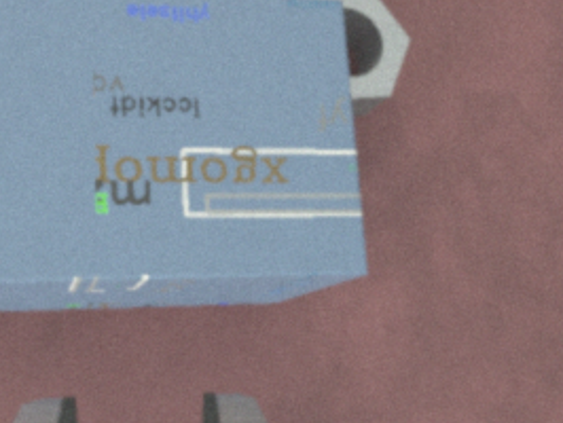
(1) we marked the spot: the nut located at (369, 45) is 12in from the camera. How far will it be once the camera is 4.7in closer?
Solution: 7.3in.
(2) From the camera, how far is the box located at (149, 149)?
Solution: 7.8in.
